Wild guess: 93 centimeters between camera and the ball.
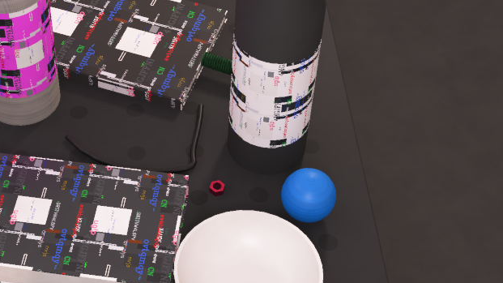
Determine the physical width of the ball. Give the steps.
Distance from the camera: about 93.2 cm
Endpoints: (281, 195), (335, 195)
Apparent size = 335 - 281 = 54 px
Focal length: about 1040 px
Actual size = distance from the camera * apparent size / focal length = 93.2 * 54 / 1040 = 4.8 cm
